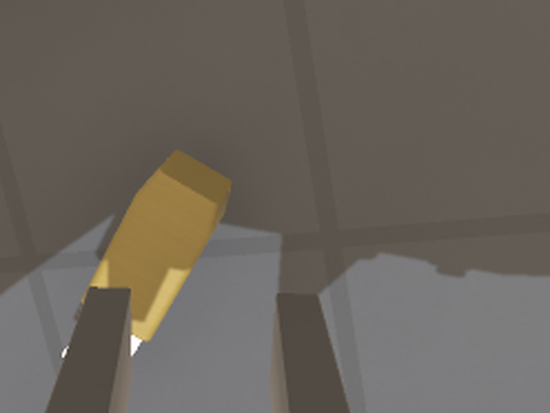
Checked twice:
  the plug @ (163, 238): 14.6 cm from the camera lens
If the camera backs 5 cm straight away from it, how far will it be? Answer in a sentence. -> That would be 19.6 cm.
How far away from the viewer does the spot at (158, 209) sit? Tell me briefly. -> 14.4 cm from the camera.
